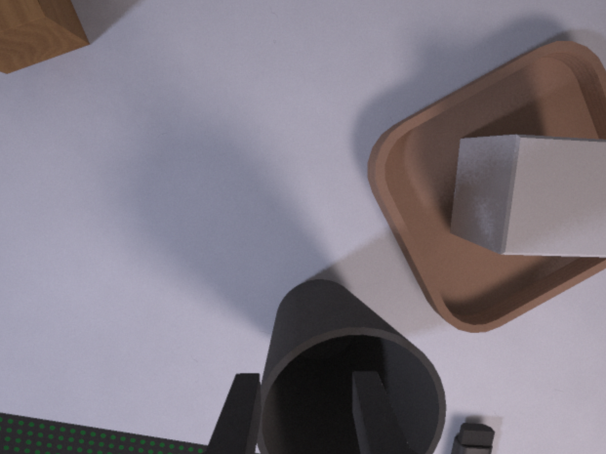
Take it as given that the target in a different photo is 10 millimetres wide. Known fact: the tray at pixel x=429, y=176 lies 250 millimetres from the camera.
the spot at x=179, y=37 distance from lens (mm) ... 225
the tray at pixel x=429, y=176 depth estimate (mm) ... 250
